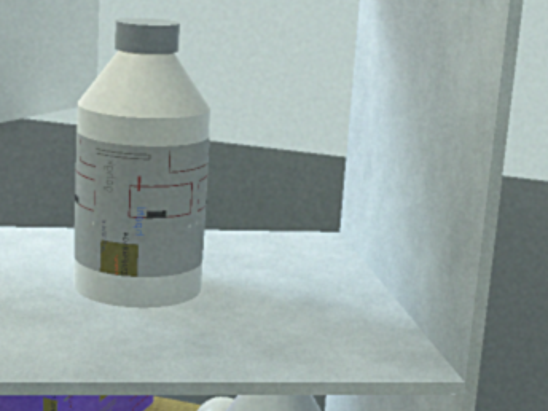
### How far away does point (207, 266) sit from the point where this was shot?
58.9 cm.

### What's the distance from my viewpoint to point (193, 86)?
52.3 cm.

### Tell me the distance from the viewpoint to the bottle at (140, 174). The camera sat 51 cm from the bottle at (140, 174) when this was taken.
51 cm.

